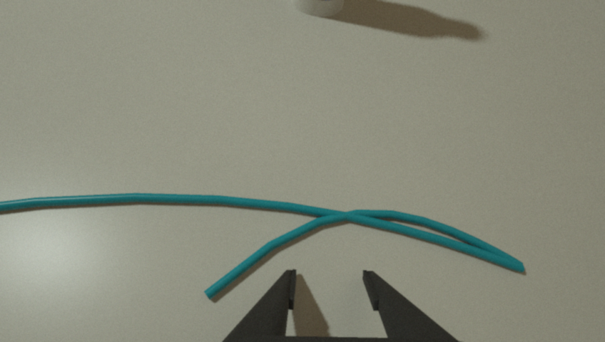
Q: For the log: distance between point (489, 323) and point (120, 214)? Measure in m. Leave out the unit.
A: 0.197
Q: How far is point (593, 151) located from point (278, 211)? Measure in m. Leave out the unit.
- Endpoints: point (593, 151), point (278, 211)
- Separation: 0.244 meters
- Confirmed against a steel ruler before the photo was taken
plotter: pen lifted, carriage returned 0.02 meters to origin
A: 0.244
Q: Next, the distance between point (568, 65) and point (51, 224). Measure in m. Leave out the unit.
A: 0.428
